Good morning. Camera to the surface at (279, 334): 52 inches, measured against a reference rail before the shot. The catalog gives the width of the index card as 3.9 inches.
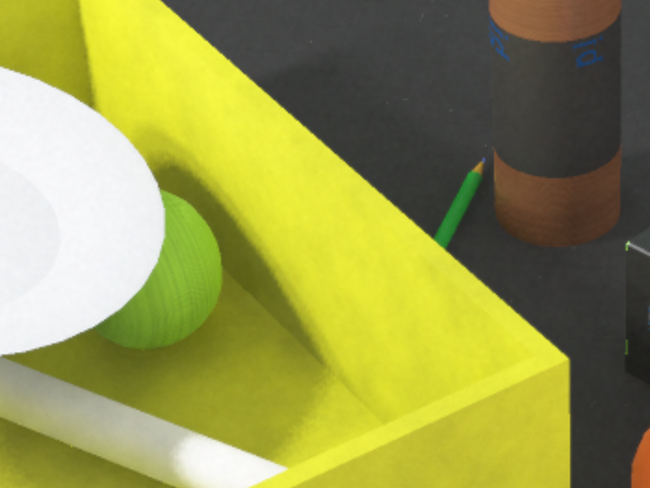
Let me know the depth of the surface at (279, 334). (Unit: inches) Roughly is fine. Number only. 52
